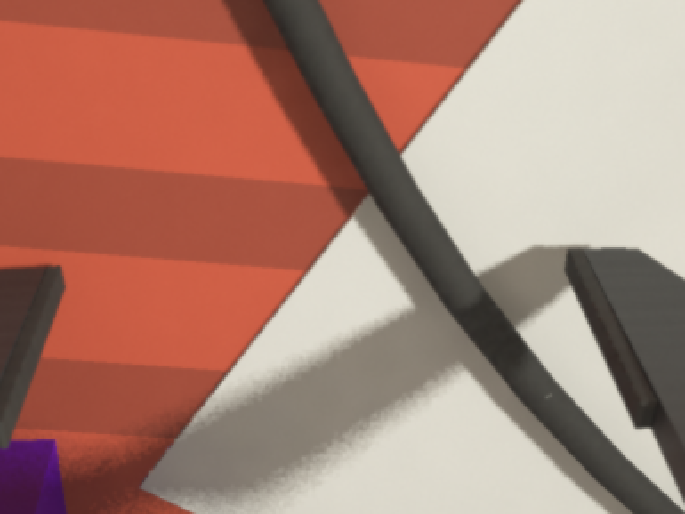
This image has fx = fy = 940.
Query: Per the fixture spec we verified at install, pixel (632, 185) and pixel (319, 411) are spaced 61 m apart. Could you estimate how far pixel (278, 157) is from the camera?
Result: roughly 133 mm
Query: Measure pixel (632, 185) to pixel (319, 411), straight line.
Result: It looks closer to 61 mm, so I'd double-check that 61 m.
